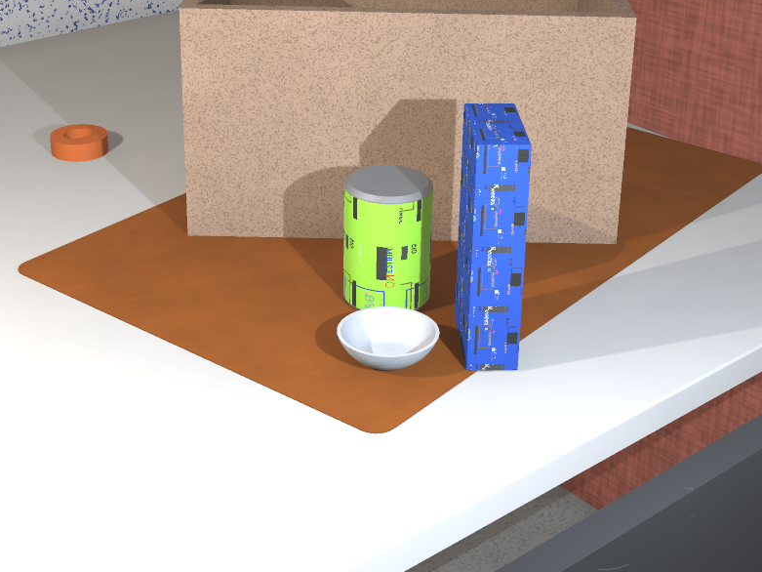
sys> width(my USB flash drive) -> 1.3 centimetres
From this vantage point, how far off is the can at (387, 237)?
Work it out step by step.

True size ~ 7.2 cm
Opposite edges: (343, 236), (430, 238)
Size in pixels = sqrt((430 - 343)**2 + (238 - 236)**2) = 87 px
Focal length ~ 1450 px
Distance from the camera = focal length * true size / size in pixels = 1450 * 7.2 / 87 = 120.0 cm
